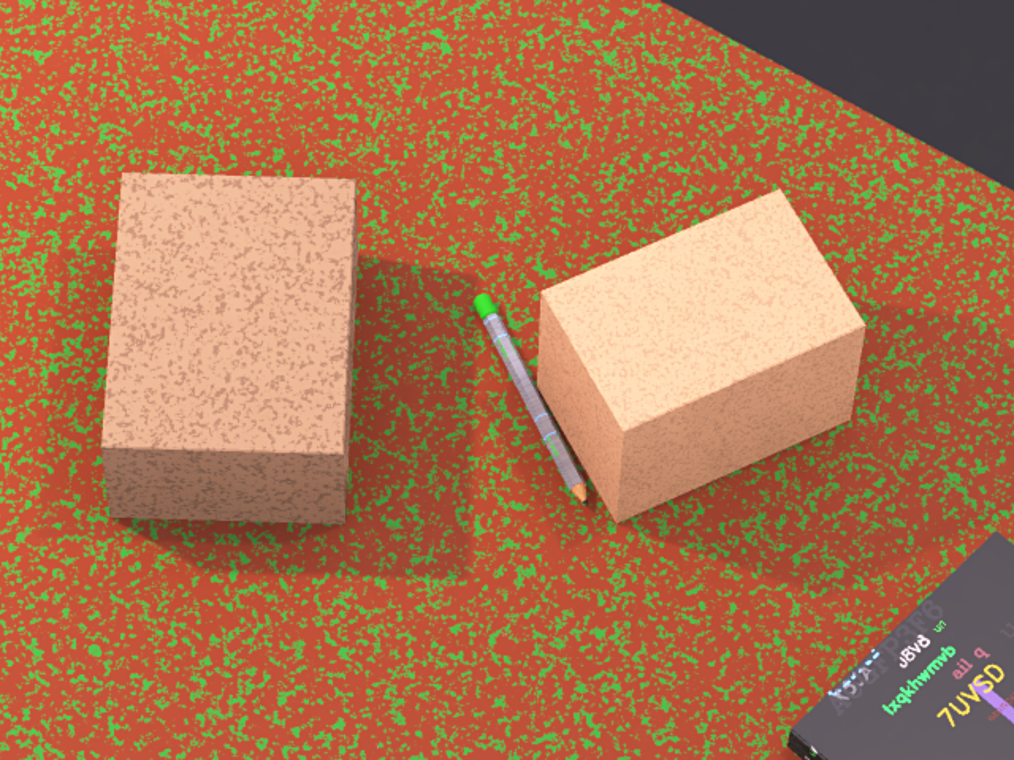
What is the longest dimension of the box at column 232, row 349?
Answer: Approx. 0.17 m.
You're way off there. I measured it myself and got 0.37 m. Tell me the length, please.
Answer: 0.37 m.
